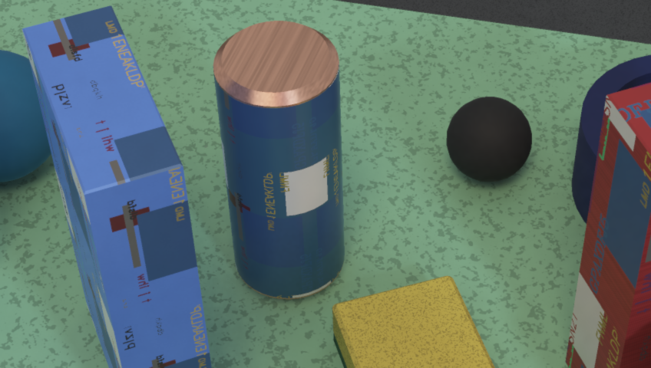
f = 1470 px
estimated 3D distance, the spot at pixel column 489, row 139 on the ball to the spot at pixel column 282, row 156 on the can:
13.5 cm
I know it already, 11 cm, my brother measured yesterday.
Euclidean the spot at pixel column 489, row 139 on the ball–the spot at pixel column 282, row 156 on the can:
11 cm
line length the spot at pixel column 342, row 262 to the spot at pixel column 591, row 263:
11.4 cm
